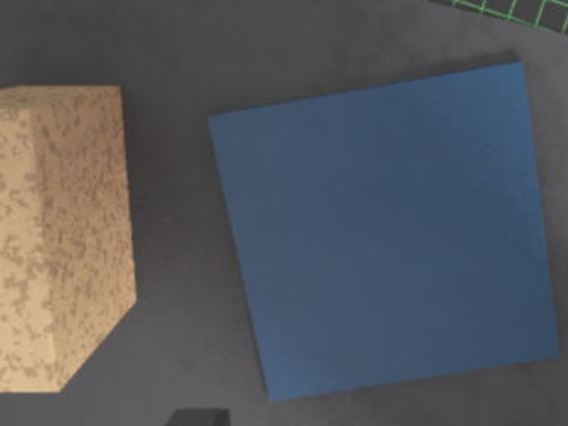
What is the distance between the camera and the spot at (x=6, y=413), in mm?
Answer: 261 mm
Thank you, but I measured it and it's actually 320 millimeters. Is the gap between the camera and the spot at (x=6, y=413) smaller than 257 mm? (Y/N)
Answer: N
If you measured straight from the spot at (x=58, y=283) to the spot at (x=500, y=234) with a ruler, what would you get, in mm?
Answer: 156 mm
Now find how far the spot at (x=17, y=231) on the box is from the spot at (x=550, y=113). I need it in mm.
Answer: 185 mm
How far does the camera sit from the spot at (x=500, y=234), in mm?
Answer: 272 mm
